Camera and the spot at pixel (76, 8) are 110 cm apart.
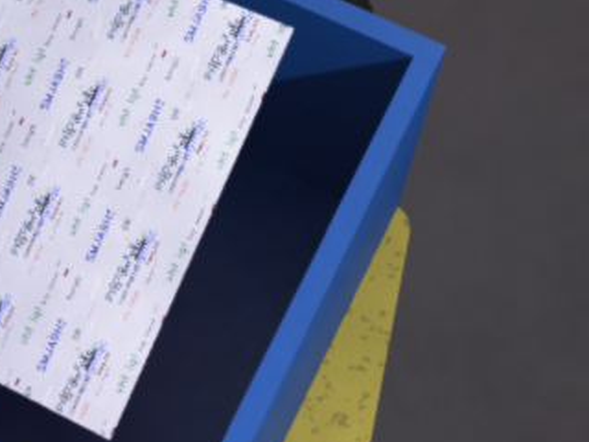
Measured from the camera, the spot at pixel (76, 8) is 110 cm away.
